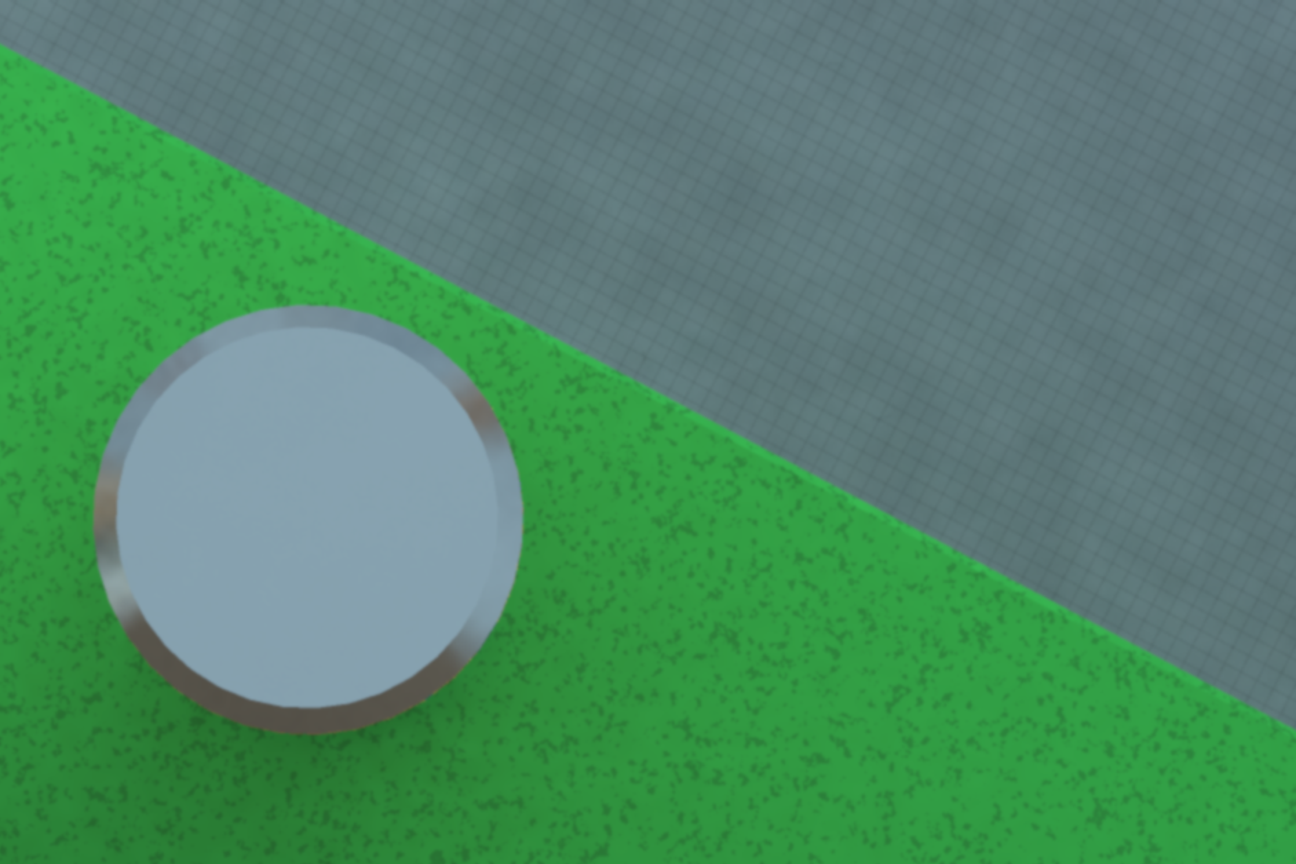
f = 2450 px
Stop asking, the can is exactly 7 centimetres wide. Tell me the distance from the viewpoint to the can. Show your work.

True size = 7.0 cm (as stated)
Opposite edges: (94, 519), (522, 519)
Size in pixels = 522 - 94 = 428 px
Distance from the camera = focal length * true size / size in pixels = 2450 * 7.0 / 428 = 40.1 cm
